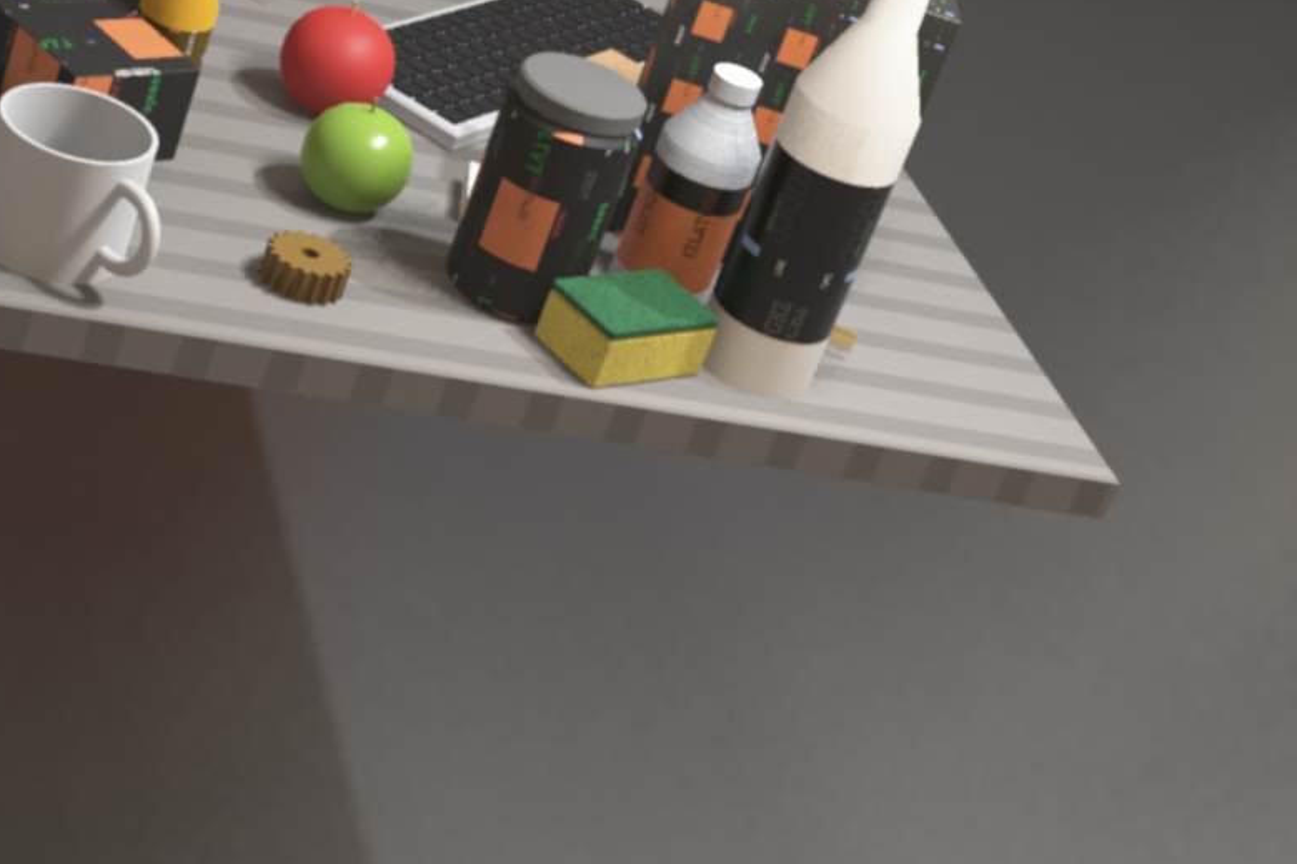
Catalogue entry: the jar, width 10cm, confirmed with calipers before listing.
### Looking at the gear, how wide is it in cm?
Approximately 6cm

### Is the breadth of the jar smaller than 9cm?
No

